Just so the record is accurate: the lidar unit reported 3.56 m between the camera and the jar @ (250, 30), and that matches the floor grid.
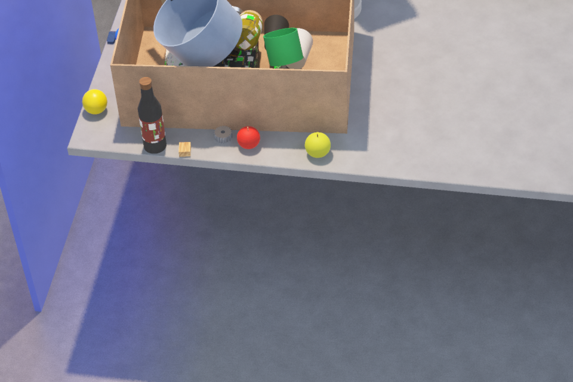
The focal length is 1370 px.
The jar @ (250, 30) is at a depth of 3.56 m.
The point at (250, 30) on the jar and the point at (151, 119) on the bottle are 0.35 m apart.
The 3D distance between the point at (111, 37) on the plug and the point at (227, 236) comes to 0.8 m.
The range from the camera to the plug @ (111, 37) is 3.86 m.
